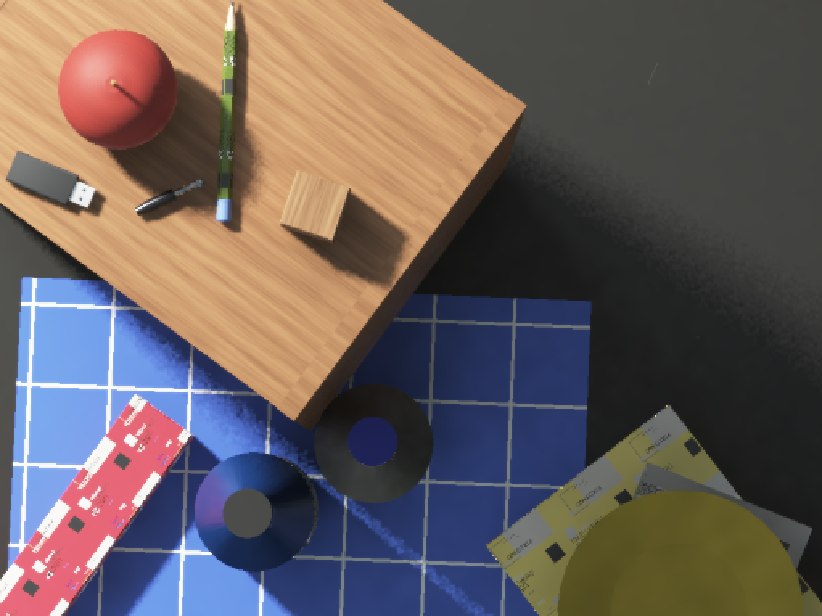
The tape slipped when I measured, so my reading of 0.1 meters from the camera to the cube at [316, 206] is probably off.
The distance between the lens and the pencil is 2.3 meters.
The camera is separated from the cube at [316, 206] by 2.3 meters.
